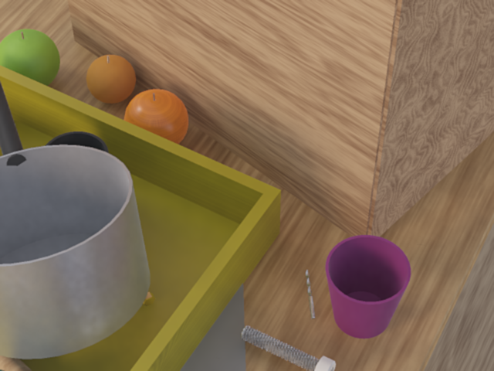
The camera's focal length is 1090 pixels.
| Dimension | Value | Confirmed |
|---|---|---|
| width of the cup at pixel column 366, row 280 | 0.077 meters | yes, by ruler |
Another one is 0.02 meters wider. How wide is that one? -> 0.097 meters.
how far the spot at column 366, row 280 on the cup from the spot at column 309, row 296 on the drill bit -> About 0.062 meters.
